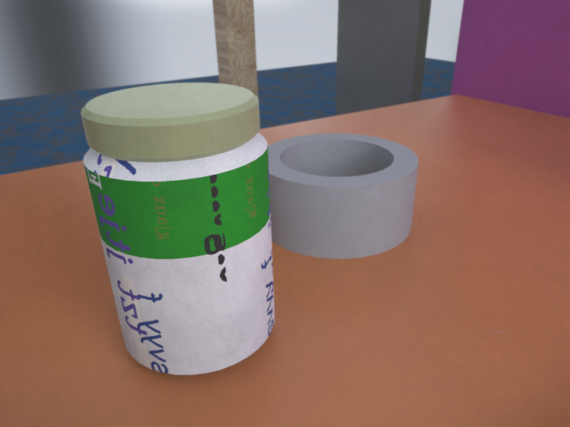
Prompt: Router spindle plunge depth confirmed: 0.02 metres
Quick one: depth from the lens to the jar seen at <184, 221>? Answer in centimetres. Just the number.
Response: 16.1

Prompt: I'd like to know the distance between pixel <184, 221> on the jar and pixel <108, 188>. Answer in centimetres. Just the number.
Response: 2.9

